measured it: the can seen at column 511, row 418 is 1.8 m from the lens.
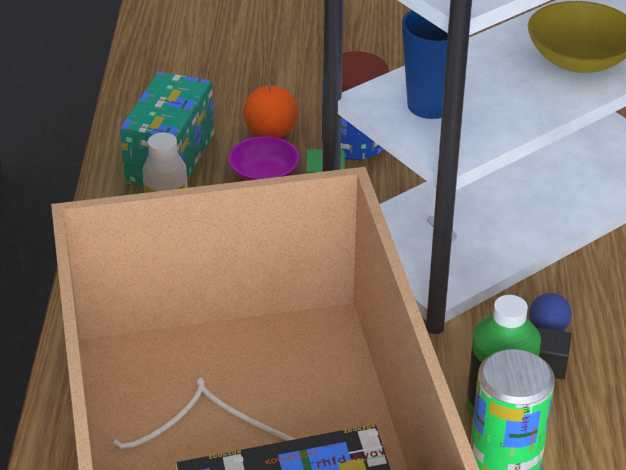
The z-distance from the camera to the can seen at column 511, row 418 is 1.8 m.
